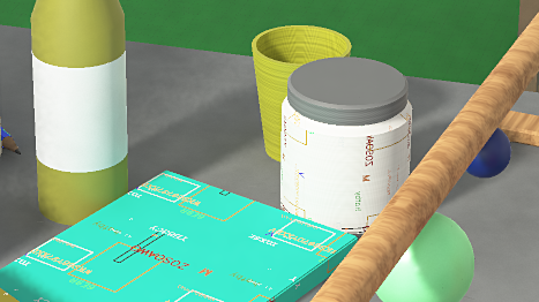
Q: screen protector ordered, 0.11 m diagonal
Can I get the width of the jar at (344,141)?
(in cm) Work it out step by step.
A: Depth ≈ 130.8 cm
Edges: (282, 145), (410, 148)
Size in the image = √((410 - 282)² + (148 - 145)²) = 128 px
Focal length ≈ 2000 px
Actual size = depth × size in the image / focal length = 130.8 × 128 / 2000 = 8.4 cm
